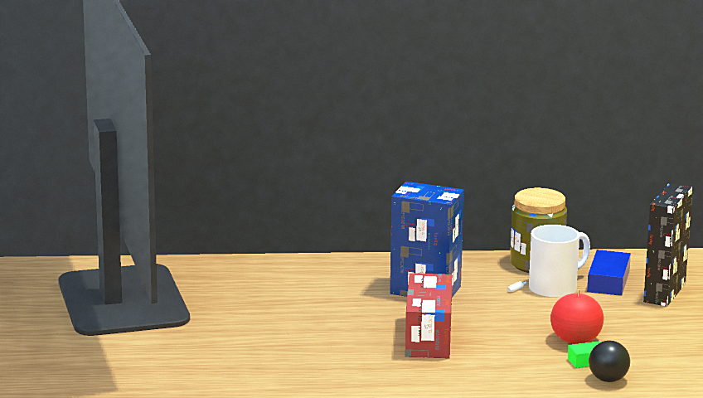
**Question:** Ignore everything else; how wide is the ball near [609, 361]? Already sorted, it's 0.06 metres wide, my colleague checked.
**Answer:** 0.06 metres

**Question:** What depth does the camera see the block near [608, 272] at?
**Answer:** approximately 3.42 metres

